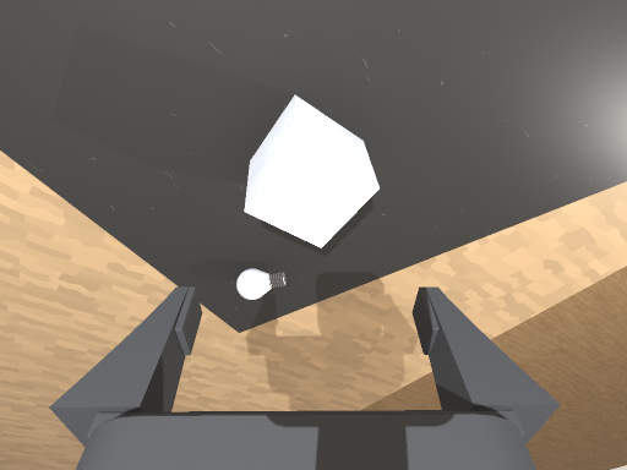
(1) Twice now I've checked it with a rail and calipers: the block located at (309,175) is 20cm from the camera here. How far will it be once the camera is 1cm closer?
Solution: Going by the figure you gave, it's 19cm.
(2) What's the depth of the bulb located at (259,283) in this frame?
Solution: Along the camera's viewing axis, the bulb located at (259,283) is 31cm out.
